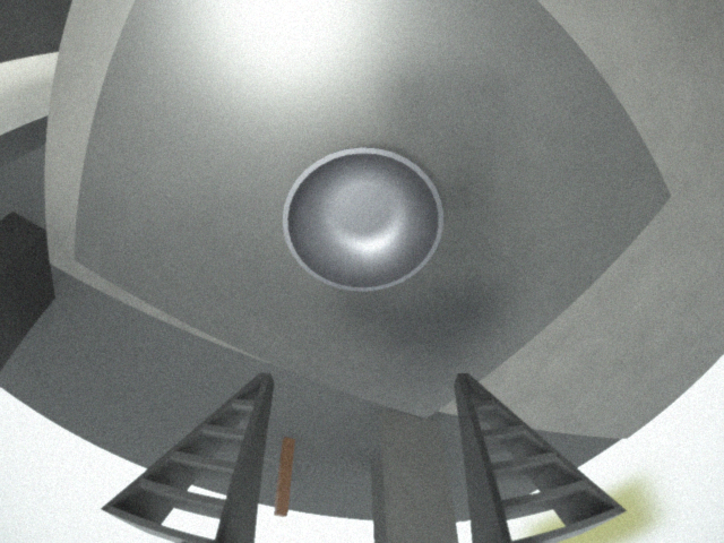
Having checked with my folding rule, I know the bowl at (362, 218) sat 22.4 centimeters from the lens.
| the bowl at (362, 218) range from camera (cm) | 22.4 |
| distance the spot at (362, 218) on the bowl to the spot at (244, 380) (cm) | 185.3 |
